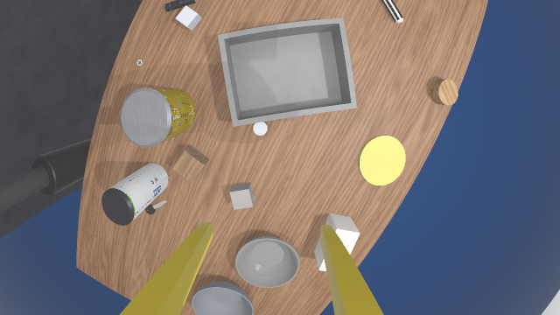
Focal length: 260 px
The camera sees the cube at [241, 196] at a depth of 0.389 m.
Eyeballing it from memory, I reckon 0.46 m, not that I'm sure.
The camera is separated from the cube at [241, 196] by 0.389 m.
